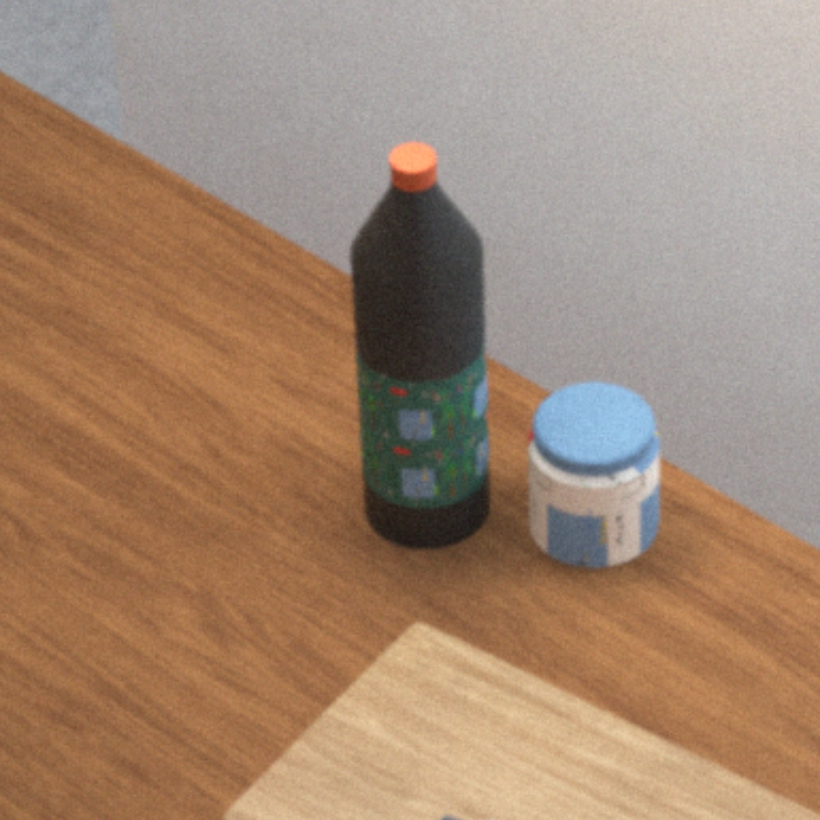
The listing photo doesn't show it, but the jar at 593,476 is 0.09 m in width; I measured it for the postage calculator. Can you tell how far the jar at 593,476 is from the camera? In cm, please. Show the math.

Actual size ~ 9.0 cm (as stated)
Edge pixels: (529, 474), (659, 474)
Size in pixels = 659 - 529 = 130 px
Focal length ~ 4340 px
Distance from the camera = focal length * actual size / size in pixels = 4340 * 9.0 / 130 = 300.5 cm
